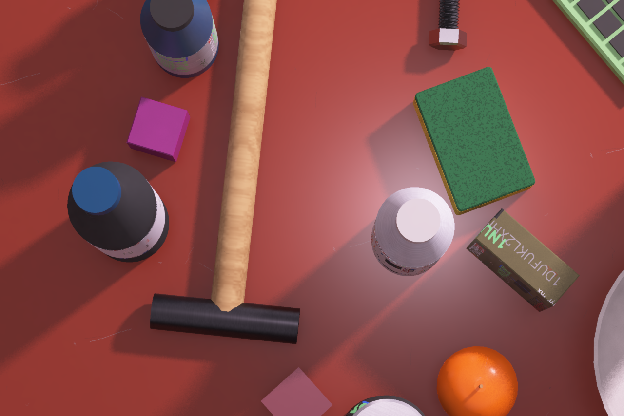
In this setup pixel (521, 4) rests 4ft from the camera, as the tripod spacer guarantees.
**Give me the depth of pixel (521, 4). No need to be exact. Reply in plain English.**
The z-distance from the camera to pixel (521, 4) is 4ft.

